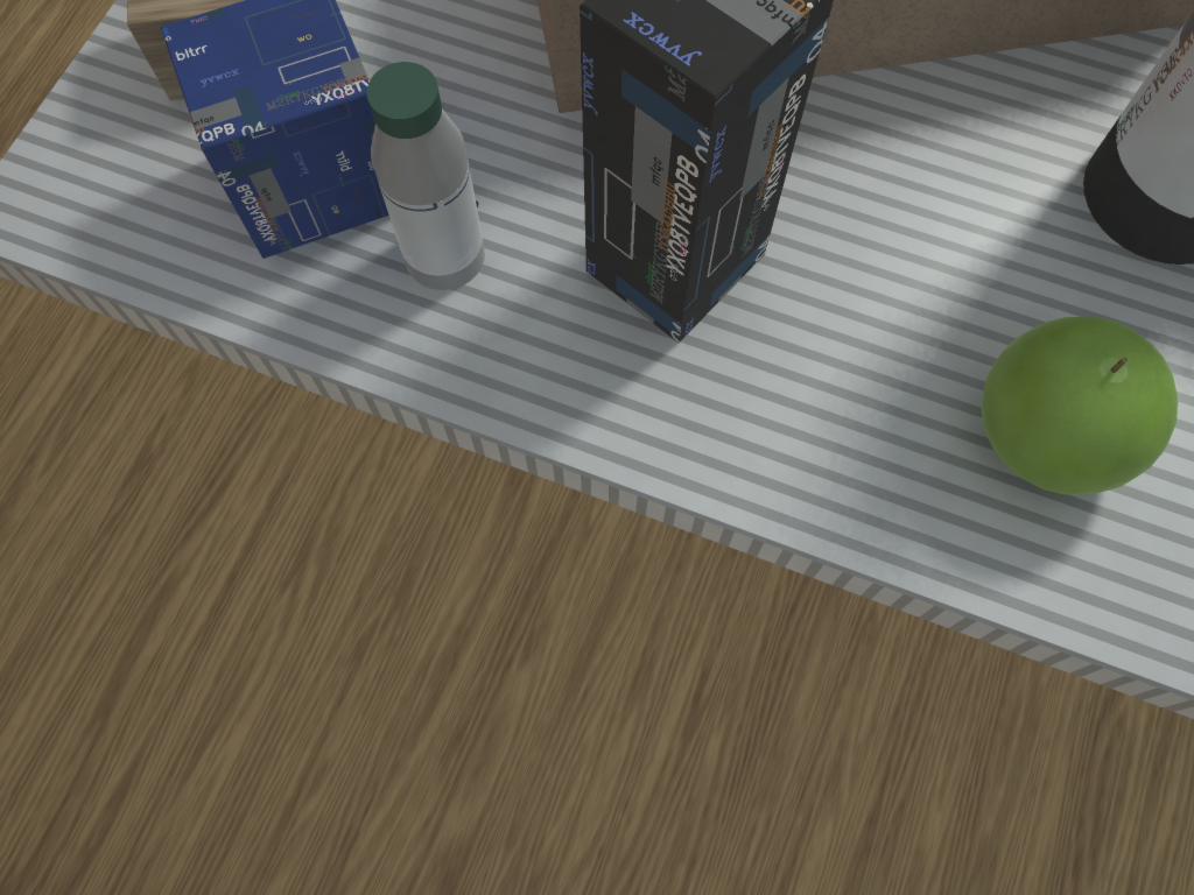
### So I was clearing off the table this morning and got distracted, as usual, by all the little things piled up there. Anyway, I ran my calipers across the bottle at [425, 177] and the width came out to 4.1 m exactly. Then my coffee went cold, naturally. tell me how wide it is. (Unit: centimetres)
That 4.1 m doesn't fit this picture. I'd estimate 4.1 centimeters.

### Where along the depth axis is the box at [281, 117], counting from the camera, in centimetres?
48.3 centimeters.

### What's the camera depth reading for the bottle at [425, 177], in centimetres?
47 centimeters.

